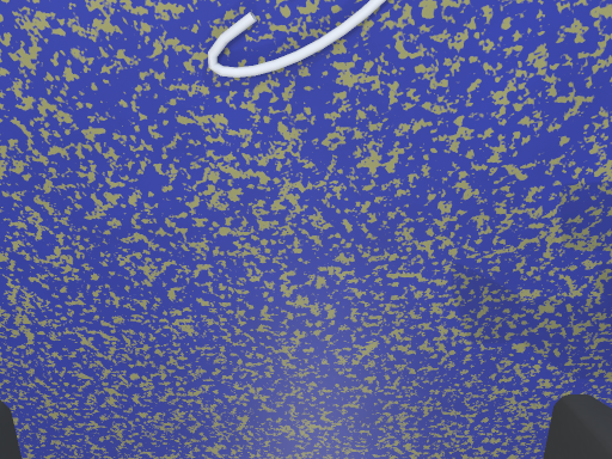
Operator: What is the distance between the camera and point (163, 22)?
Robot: About 301 mm
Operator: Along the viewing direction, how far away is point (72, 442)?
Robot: About 587 mm
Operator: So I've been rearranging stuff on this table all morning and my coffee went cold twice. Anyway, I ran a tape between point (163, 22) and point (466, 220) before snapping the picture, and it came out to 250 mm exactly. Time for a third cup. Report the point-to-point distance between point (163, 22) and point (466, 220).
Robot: 250 mm
